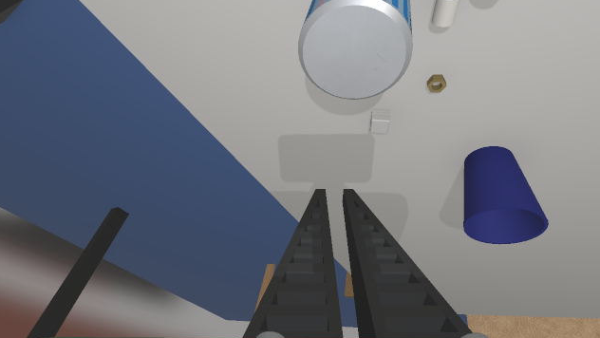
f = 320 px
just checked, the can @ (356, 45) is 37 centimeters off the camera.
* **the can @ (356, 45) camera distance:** 37 centimeters.
